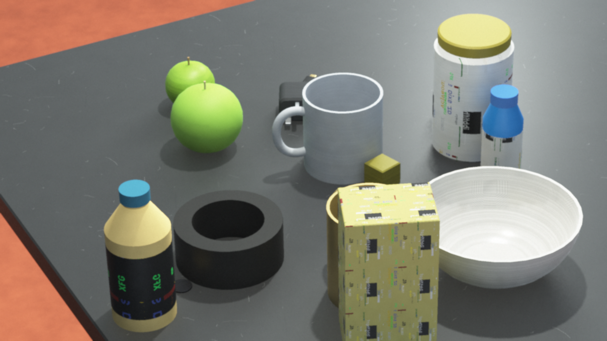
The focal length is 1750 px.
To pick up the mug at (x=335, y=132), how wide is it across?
0.12 metres
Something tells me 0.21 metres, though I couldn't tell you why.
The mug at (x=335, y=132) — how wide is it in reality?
0.12 metres
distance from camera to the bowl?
1.86 metres
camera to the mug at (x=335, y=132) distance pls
1.92 metres
